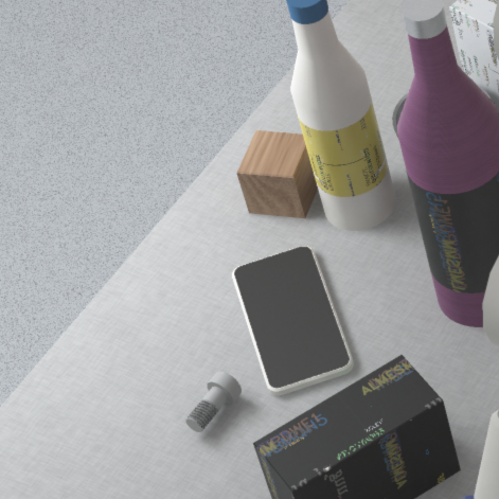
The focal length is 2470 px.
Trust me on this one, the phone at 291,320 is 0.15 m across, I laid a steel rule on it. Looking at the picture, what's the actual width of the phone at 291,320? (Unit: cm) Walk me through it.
Actual size = 15.0 cm (given)
So the width is 15.0 cm.
